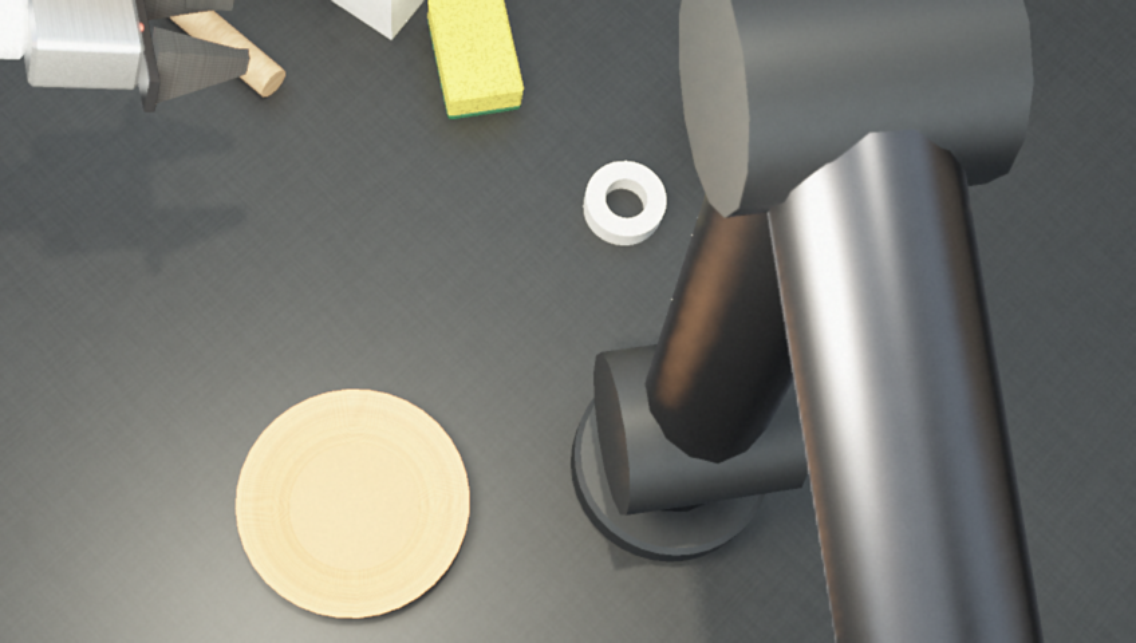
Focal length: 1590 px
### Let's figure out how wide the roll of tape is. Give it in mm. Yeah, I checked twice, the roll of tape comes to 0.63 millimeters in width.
It looks closer to 57 millimeters, so I'd double-check that 0.63 millimeters.

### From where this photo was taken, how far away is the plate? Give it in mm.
I'd estimate 1088 millimeters.

